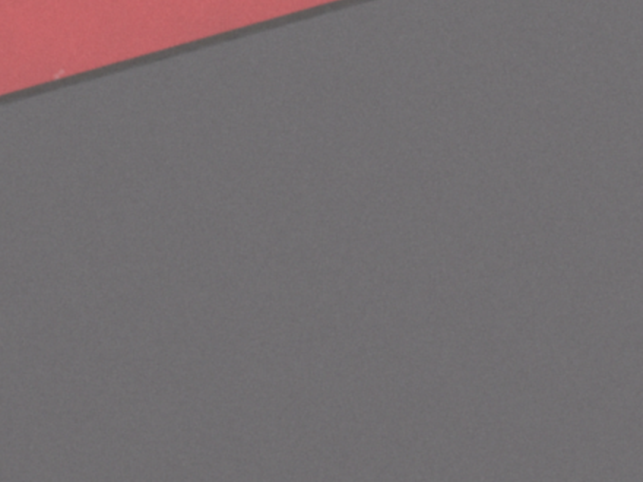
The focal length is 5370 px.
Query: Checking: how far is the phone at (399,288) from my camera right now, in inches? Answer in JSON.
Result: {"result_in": 26.9}
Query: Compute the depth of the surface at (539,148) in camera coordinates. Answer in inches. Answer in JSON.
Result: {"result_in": 27.1}
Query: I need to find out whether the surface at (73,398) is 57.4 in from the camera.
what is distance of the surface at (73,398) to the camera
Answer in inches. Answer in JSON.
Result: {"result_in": 26.8}
